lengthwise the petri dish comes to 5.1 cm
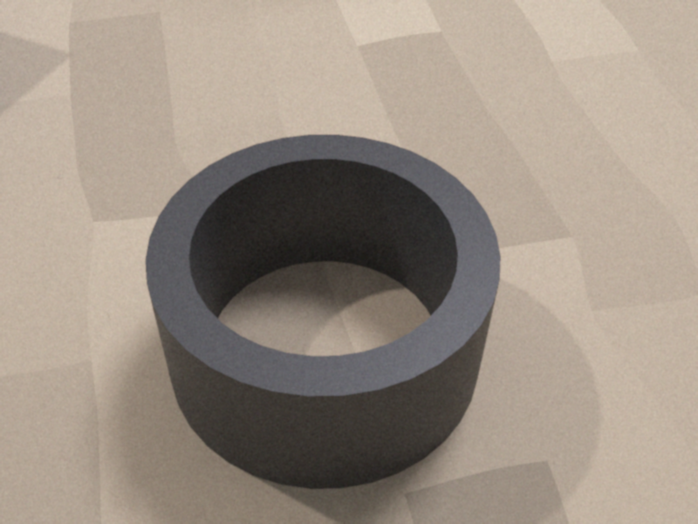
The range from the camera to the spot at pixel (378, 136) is 34.9 cm.
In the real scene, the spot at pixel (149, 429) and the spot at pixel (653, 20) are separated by 30.8 cm, point to point.
